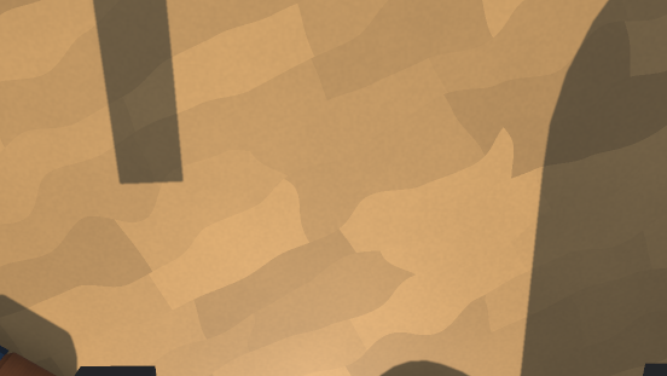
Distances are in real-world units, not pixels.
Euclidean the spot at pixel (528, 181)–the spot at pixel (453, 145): 15 millimeters
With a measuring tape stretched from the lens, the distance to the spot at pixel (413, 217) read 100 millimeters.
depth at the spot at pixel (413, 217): 100 millimeters
